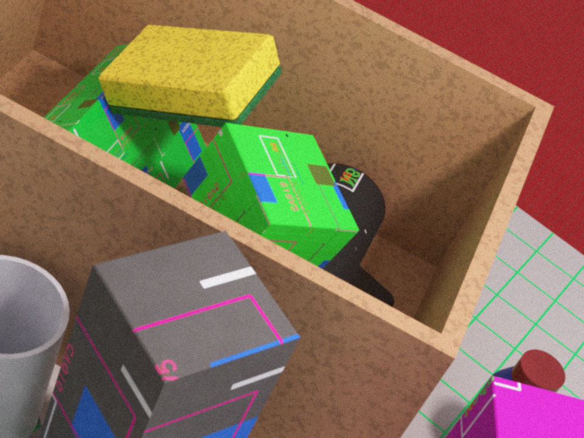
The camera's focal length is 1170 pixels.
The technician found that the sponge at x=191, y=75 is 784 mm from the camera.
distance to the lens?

The range from the camera to the sponge at x=191, y=75 is 784 mm.

